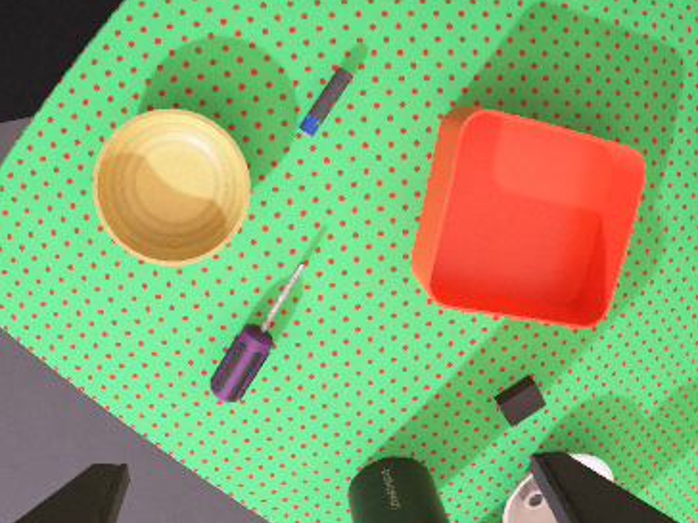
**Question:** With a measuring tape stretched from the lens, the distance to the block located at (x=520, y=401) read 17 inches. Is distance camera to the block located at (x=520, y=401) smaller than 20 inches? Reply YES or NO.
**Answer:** YES.

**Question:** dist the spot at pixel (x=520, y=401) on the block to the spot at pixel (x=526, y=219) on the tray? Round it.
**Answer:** 5 inches.

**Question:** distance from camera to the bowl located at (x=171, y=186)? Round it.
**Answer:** 14 inches.

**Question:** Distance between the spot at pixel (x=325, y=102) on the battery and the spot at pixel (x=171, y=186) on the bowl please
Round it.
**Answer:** 4 inches.

